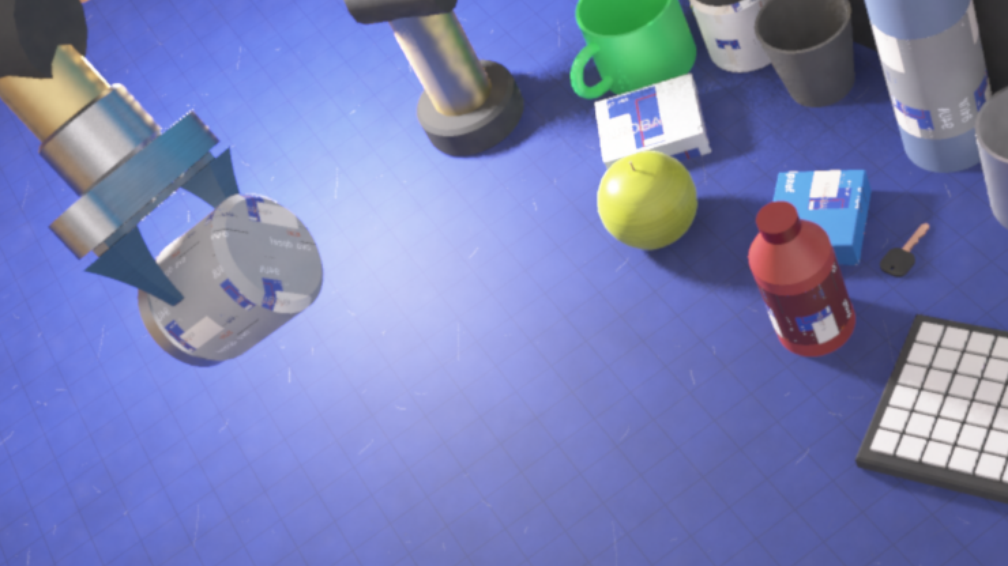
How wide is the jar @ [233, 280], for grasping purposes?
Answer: Around 84 mm.
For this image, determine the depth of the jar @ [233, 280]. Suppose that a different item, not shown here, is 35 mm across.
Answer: Around 1030 mm.
